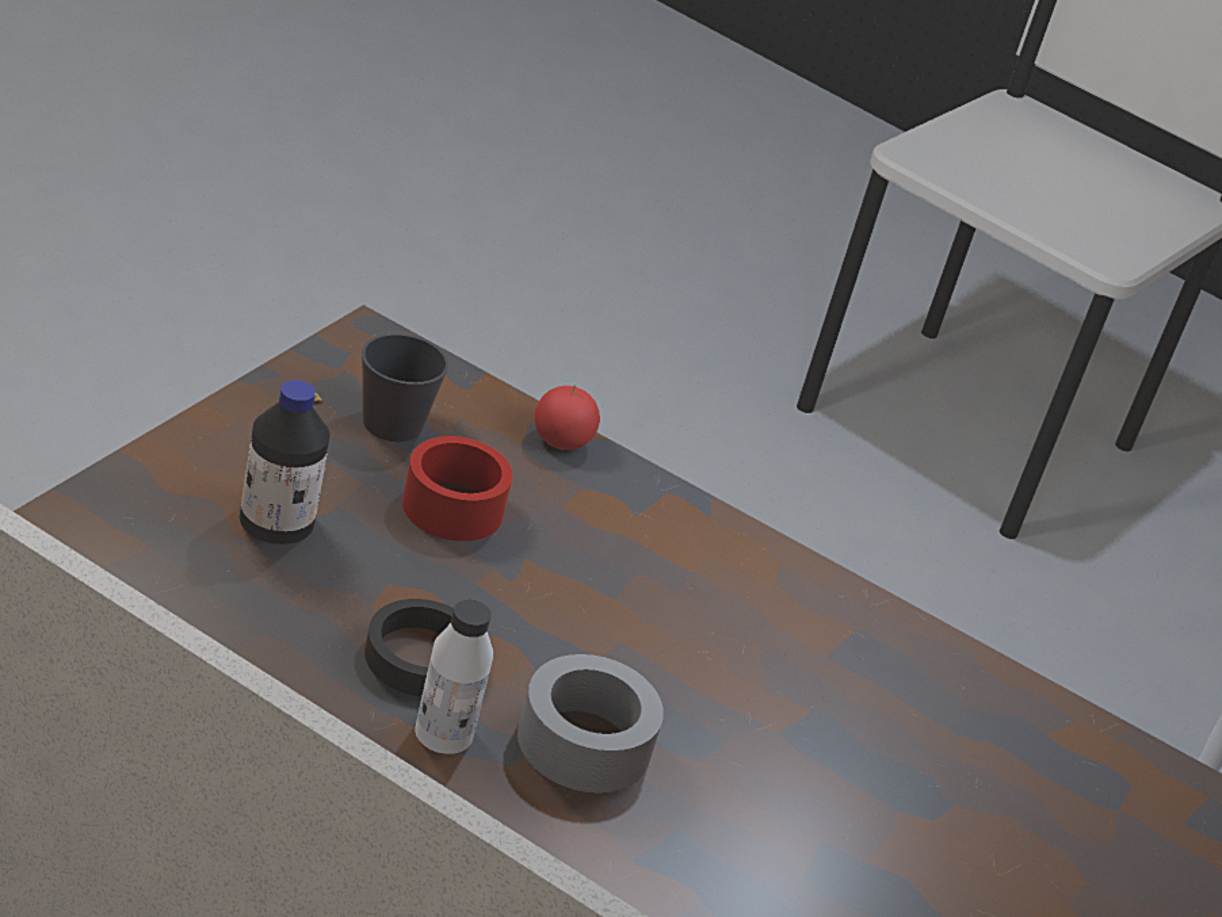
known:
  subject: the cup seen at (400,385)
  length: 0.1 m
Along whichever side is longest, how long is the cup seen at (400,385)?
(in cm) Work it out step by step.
Actual size: about 10.0 cm (as stated)
There's nothing to calculate: the length is 10.0 cm.
